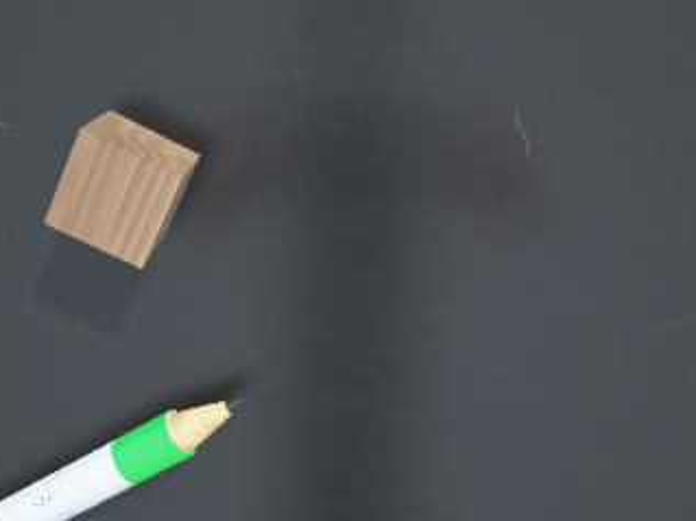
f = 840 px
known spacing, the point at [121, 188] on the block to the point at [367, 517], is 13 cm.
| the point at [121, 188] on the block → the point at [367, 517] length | 13 cm |
